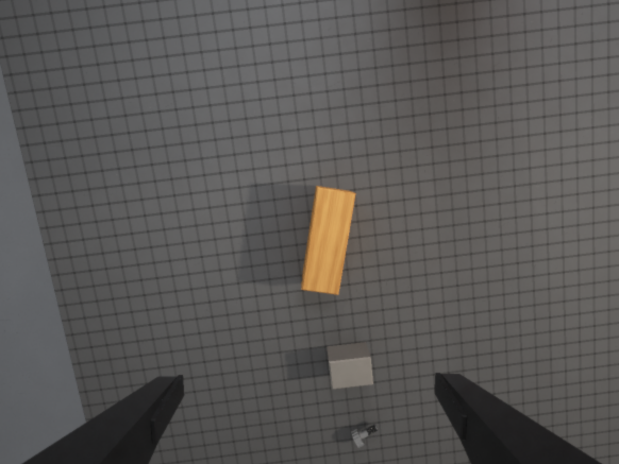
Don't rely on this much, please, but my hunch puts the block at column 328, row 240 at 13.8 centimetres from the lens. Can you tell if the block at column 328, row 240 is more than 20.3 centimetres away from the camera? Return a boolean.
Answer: true
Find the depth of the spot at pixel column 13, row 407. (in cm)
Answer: 133.8 centimetres
